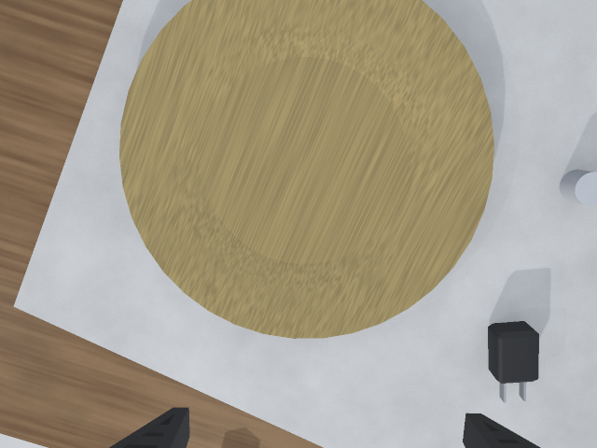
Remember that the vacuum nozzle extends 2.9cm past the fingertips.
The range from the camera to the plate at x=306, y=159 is 25.3cm.
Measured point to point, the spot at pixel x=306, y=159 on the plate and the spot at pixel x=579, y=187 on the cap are 15.6cm apart.
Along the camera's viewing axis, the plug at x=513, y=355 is 25.9cm out.
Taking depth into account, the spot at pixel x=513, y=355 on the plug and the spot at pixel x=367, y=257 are 10.7cm apart.
